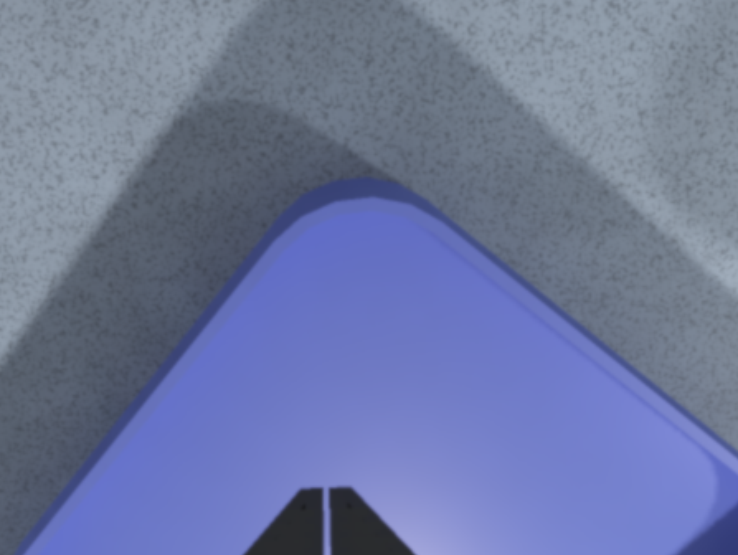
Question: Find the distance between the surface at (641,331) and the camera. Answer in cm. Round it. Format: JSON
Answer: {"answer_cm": 24}

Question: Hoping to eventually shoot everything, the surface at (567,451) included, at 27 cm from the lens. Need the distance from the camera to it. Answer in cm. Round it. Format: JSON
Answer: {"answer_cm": 25}

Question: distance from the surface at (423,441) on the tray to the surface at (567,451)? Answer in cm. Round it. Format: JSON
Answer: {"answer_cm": 6}

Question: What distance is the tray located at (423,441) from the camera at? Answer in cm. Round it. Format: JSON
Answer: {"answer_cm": 24}

